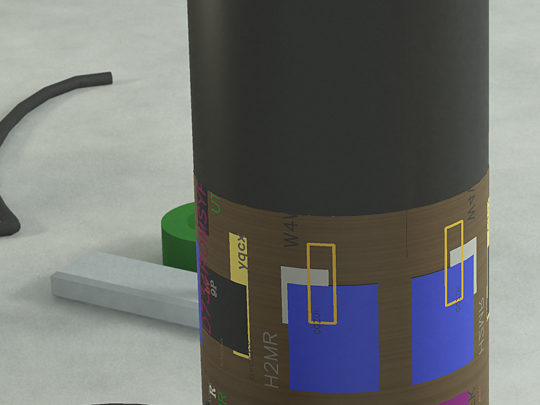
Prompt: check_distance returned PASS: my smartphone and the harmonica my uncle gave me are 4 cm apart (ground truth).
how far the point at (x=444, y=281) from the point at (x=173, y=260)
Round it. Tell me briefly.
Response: 36 cm or so.

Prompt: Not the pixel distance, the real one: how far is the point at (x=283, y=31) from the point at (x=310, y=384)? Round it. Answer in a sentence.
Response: My estimate is 11 cm.

